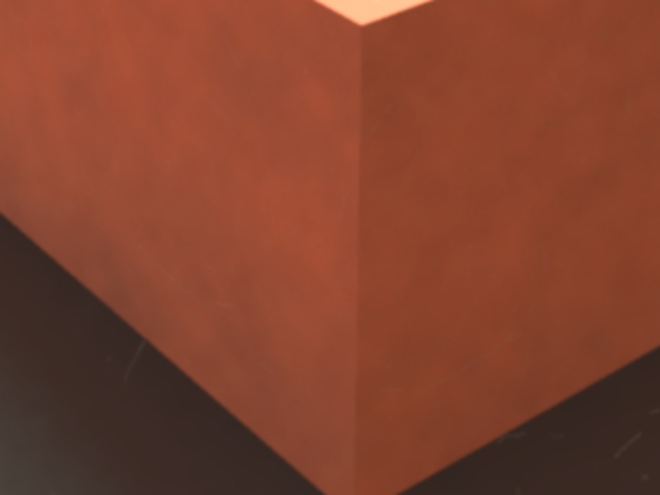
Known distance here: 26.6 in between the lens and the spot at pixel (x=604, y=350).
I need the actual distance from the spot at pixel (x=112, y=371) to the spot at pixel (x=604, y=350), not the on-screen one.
7.9 in
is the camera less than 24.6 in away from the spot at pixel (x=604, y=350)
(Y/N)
N
